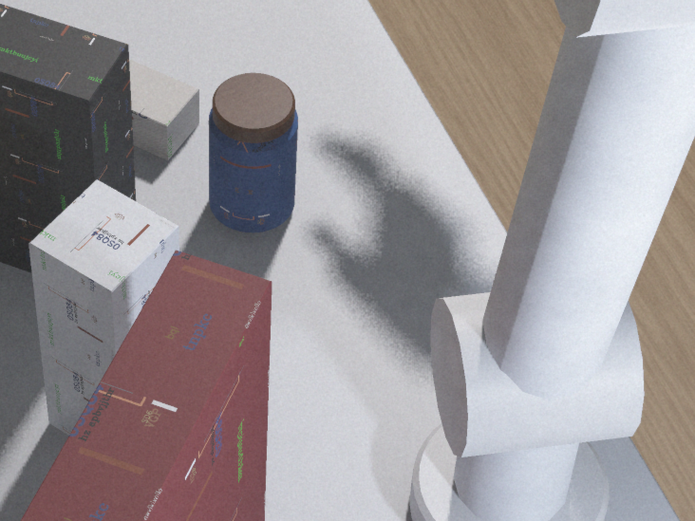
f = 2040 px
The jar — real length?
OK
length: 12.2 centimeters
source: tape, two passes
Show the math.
Real span = 12.2 cm (your figure)
Answer: 12.2 cm
